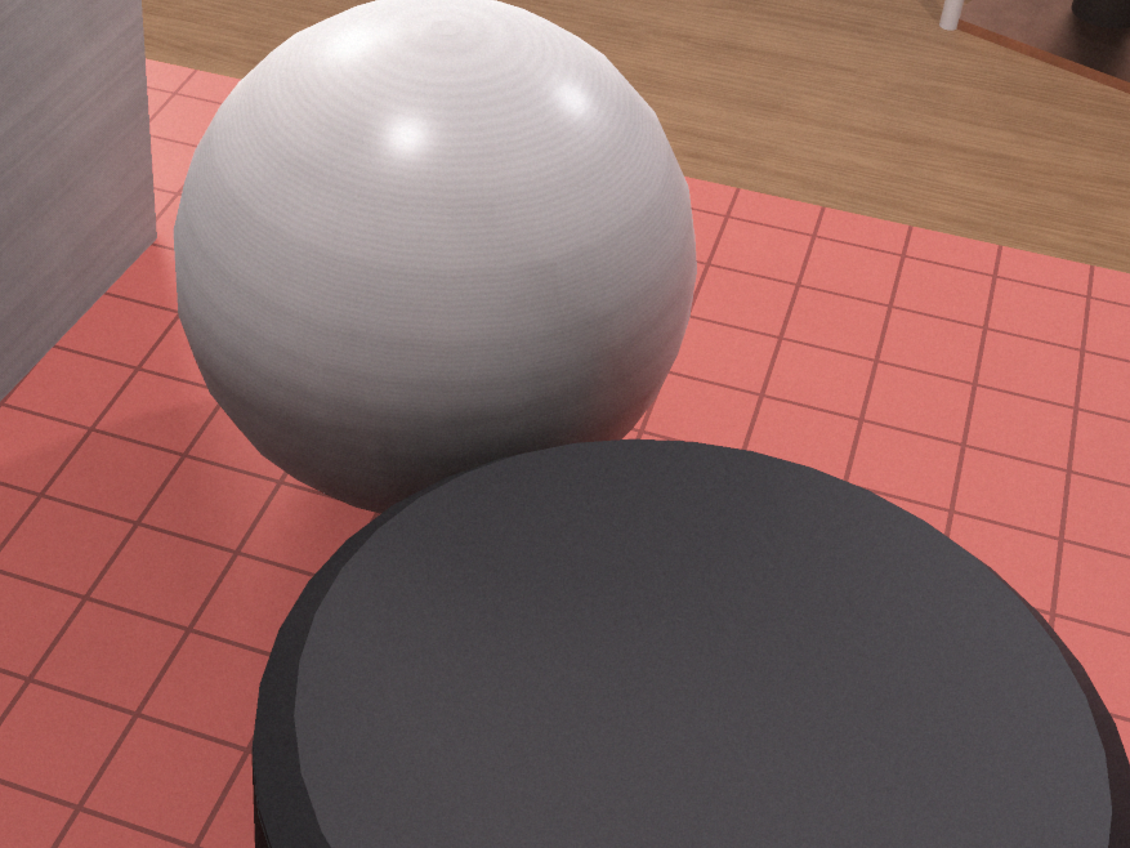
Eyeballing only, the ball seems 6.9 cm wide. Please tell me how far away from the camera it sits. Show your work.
Real size ≈ 6.3 cm
Endpoints: (179, 318), (677, 164)
Apparent size = √((677 - 179)² + (318 - 164)²) = 521 px
Focal length ≈ 1810 px
Distance = focal length × real size / apparent size = 1810 × 6.3 / 521 = 21.9 cm
